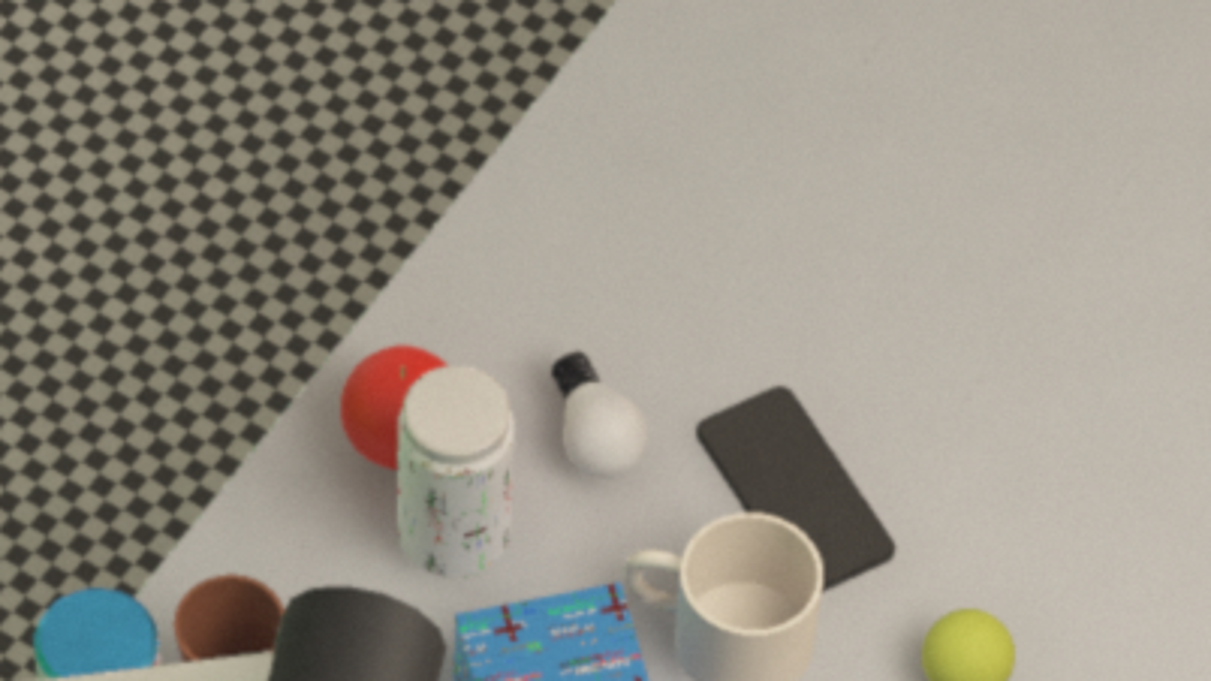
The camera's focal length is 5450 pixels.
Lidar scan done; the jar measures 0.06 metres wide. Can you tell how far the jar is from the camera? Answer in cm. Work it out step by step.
Real size = 6.0 cm, as given
Edge pixels: (399, 471), (510, 471)
Size in pixels = 510 - 399 = 111 px
Depth = focal length · real size / size in pixels = 5450 · 6.0 / 111 = 294.6 cm
